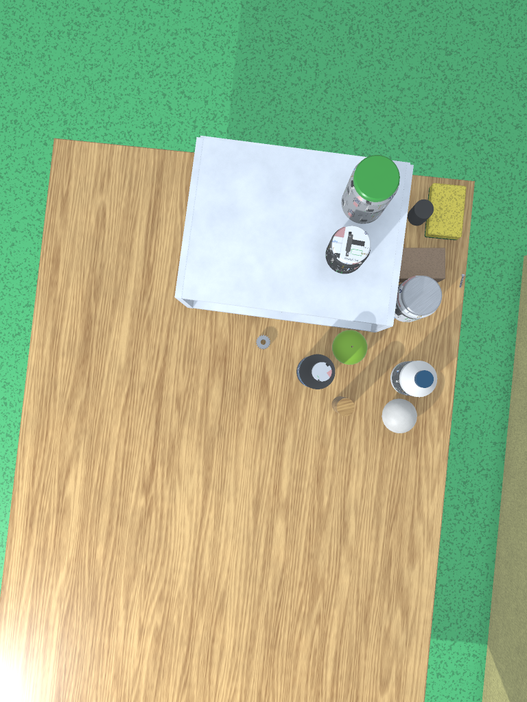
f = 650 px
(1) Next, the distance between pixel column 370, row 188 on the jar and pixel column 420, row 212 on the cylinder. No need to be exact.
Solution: 29 centimeters.
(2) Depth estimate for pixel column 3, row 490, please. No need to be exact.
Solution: 189 centimeters.
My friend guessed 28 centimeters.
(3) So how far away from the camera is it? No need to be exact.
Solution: 189 centimeters.
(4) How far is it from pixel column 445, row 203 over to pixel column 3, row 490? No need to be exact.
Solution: 147 centimeters.
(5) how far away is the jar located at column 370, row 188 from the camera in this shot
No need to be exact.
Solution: 93 centimeters.
